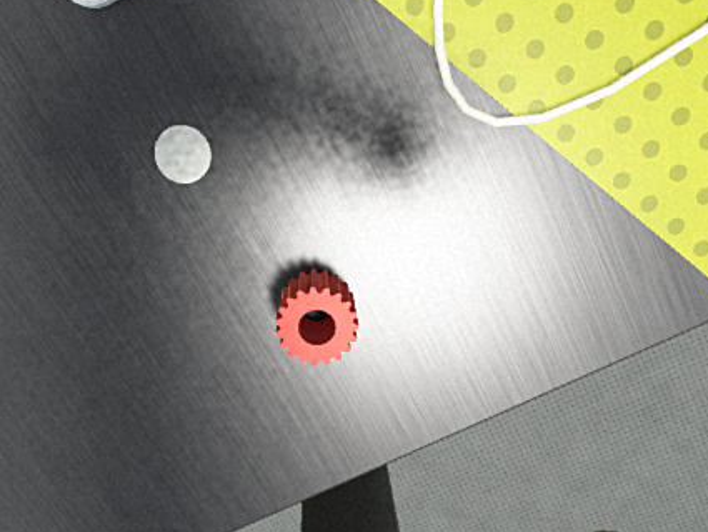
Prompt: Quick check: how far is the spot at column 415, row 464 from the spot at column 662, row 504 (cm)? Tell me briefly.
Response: Just about 55 cm.

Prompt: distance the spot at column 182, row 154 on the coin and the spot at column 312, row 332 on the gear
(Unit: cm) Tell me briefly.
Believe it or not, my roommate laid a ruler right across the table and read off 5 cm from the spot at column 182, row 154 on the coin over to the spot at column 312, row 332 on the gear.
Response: No need to estimate: it's 5 cm.

